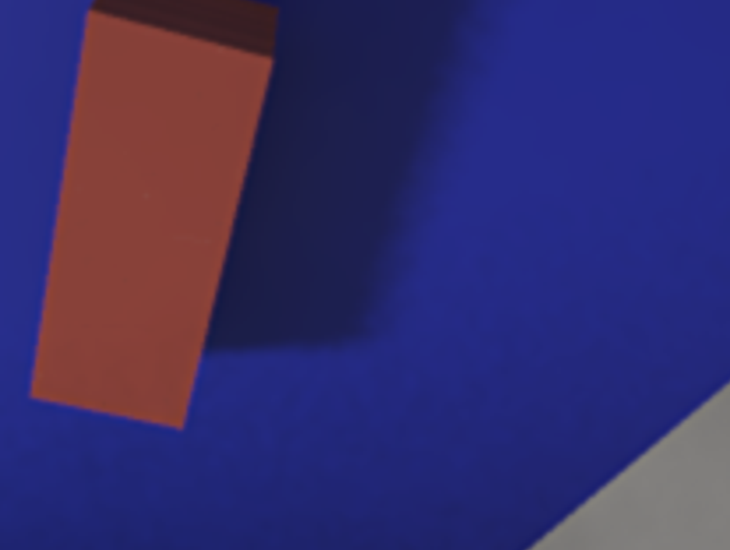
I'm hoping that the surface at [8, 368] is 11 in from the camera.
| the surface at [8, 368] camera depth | 8.4 in |
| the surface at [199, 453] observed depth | 8.8 in |
